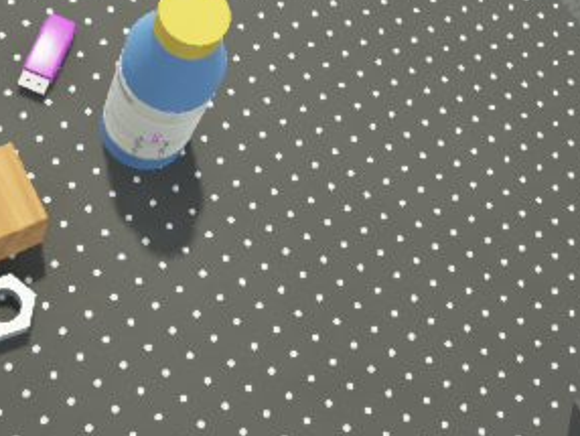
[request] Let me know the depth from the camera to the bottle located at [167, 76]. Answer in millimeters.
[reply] 400 mm.
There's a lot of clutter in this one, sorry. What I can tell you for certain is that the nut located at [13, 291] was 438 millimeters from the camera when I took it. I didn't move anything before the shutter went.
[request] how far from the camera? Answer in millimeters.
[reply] 438 mm.
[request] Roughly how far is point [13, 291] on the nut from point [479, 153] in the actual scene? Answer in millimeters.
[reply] 275 mm.
